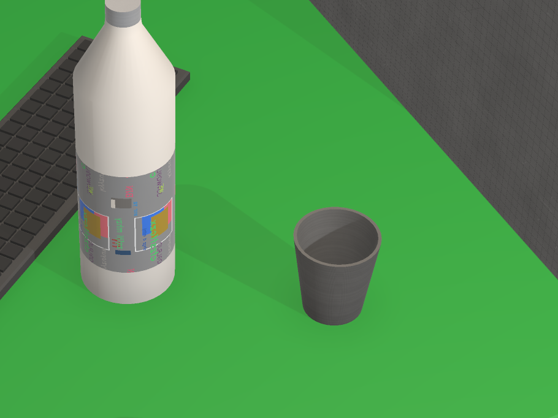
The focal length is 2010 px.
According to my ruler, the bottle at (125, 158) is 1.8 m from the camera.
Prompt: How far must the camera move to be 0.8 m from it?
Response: 1 m

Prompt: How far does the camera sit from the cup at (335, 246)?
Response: about 1.92 m

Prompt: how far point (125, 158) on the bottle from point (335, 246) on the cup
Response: about 0.24 m

